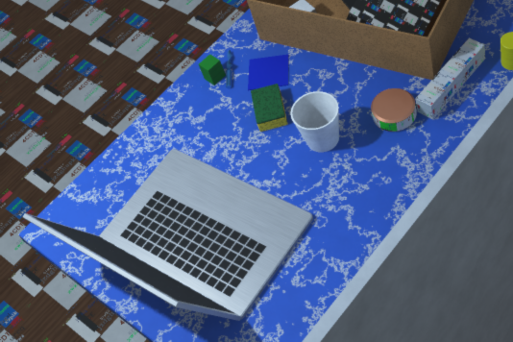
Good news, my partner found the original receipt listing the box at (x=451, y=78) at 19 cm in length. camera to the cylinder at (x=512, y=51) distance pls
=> approx. 173 cm
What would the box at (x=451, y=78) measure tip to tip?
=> 19 cm
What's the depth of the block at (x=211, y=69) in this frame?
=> approx. 188 cm
